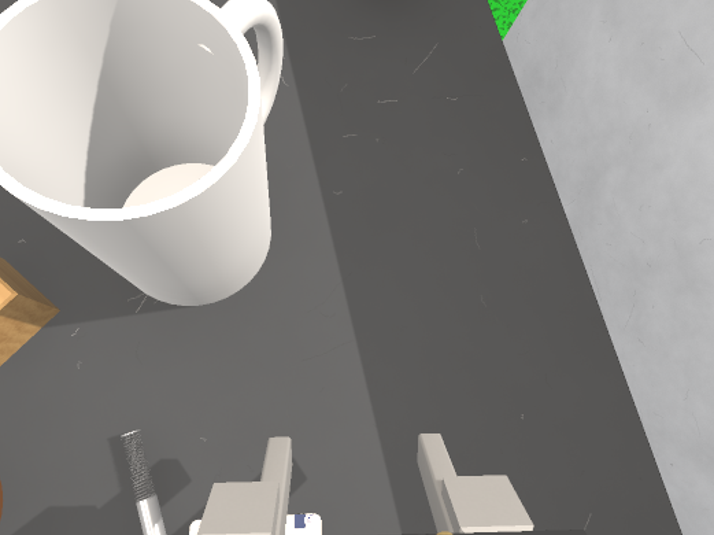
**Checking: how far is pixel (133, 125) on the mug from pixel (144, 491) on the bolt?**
About 0.146 metres.

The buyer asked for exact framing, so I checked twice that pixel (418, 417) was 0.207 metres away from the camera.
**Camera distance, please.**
0.207 metres.

